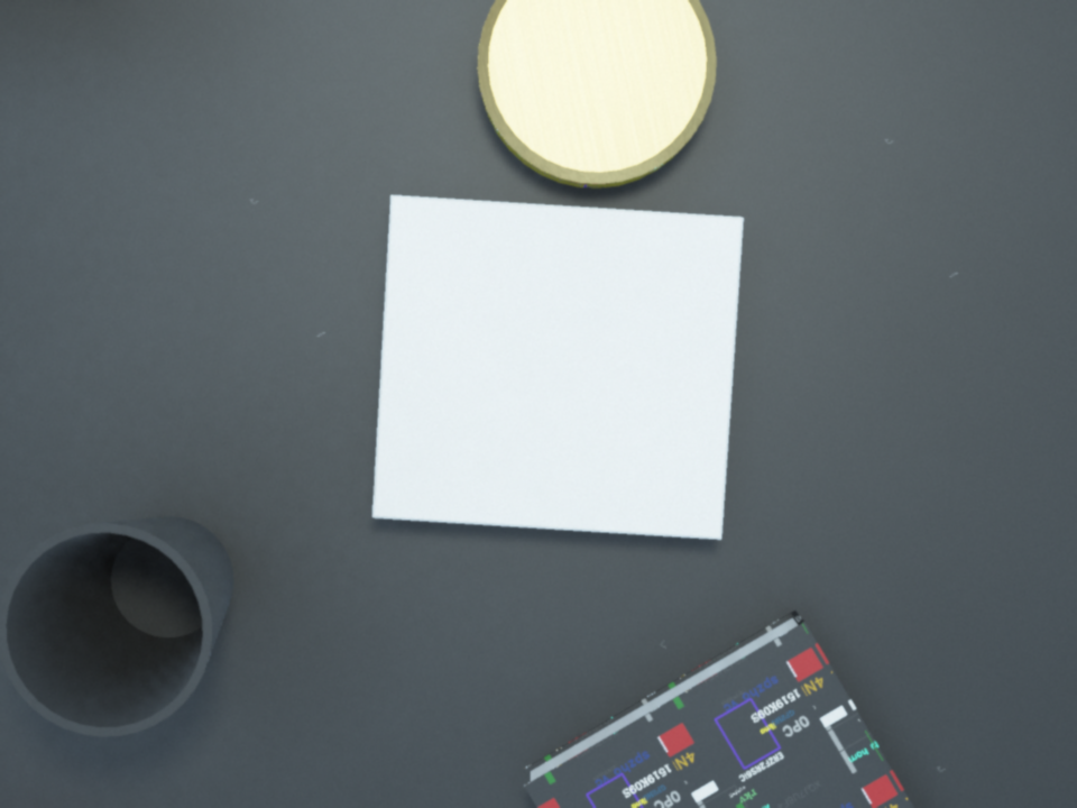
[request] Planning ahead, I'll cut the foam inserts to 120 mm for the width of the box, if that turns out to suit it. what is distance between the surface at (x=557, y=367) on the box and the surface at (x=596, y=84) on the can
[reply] about 101 mm
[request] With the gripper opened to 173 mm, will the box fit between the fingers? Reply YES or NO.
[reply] YES
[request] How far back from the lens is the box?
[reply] about 688 mm
